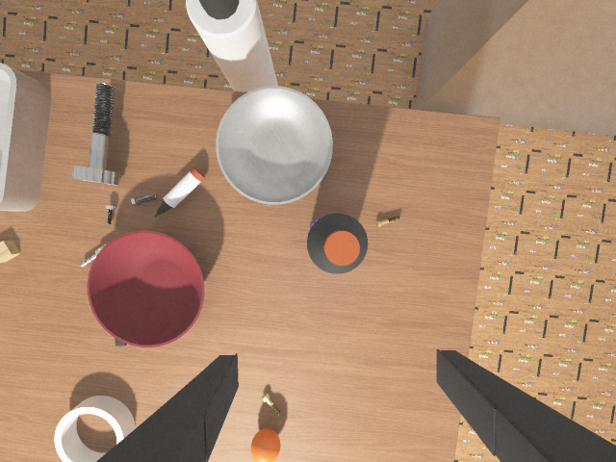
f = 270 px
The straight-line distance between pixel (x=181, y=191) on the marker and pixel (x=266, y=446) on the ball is 0.35 meters.
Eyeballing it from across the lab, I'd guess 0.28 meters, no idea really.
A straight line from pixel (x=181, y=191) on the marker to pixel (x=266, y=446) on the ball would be 0.35 meters long.
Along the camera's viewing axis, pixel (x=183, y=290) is 0.38 meters out.
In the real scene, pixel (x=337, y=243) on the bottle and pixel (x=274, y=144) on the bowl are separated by 0.197 meters, point to point.
